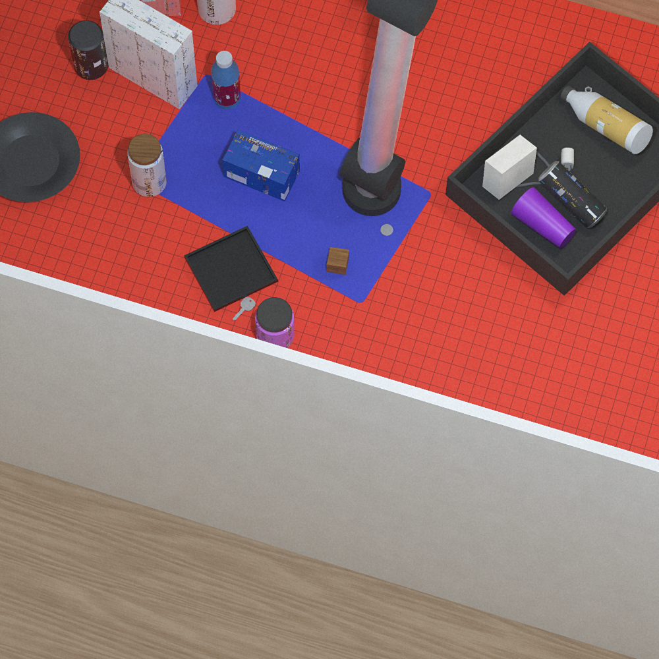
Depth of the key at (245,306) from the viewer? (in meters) 4.35 metres.
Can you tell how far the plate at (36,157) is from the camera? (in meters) 4.47 metres.
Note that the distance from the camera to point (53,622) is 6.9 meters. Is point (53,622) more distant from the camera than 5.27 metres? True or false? True.
